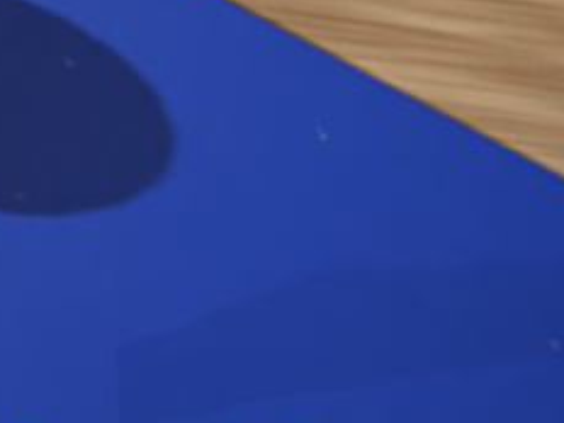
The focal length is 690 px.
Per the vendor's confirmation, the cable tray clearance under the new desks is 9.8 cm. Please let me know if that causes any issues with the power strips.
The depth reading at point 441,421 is 14.4 cm.
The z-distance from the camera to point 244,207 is 13 cm.
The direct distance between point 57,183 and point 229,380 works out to 5.1 cm.
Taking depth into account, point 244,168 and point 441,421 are 6.5 cm apart.
